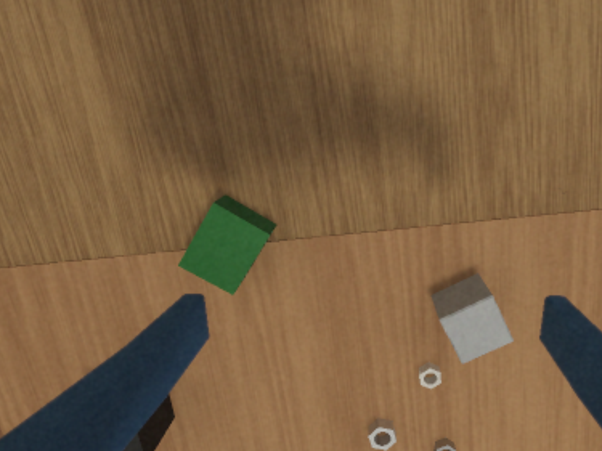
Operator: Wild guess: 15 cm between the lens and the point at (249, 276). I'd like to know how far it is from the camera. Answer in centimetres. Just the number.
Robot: 25.2
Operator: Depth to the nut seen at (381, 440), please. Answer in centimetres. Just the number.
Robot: 26.7
